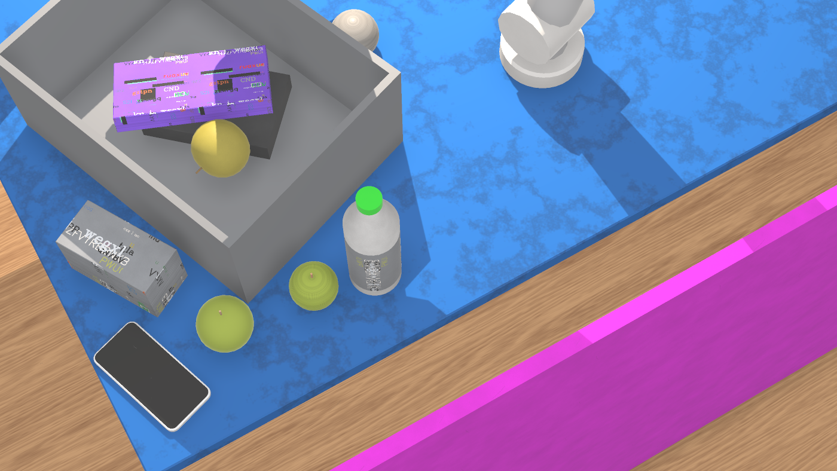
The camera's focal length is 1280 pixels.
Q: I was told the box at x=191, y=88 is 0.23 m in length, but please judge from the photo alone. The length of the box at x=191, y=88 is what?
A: About 0.2 m, I think.
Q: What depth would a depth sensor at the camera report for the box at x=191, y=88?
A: The box at x=191, y=88 sits about 1.61 m away.
